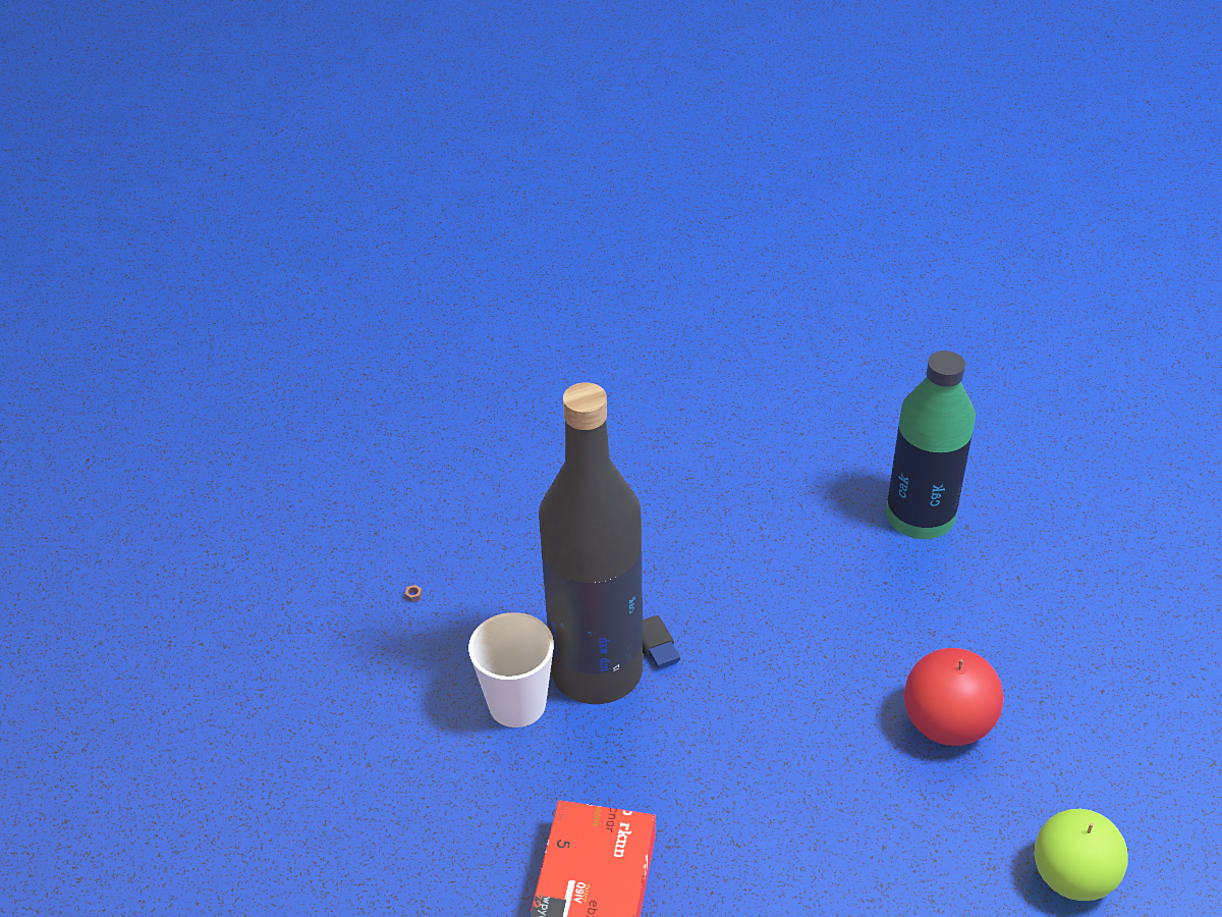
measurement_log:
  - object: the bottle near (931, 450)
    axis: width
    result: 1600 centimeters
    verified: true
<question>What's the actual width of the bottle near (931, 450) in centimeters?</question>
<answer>1600 centimeters can't be right. It looks like about 6 centimeters.</answer>
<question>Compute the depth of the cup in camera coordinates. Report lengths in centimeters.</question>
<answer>Approx. 126 centimeters.</answer>
